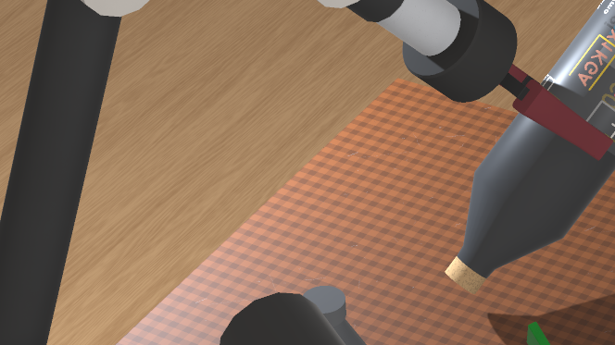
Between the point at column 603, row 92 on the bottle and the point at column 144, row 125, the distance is 166 cm.
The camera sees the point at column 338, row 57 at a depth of 330 cm.
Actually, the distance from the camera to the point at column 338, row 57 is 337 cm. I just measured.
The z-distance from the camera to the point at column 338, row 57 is 337 cm.
